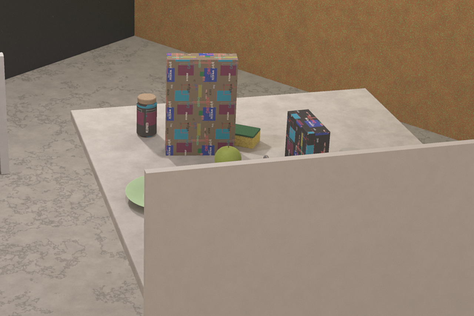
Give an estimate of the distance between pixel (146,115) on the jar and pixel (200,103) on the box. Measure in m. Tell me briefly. It comes to 0.21 m.
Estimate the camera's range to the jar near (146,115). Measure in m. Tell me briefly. It's about 3.38 m away.
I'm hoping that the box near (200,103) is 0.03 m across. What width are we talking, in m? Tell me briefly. 0.2 m, roughly.
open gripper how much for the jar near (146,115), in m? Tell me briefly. That'd be about 0.06 m.
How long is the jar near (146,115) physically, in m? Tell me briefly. 0.13 m, roughly.
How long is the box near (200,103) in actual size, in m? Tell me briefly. Approximately 0.3 m.
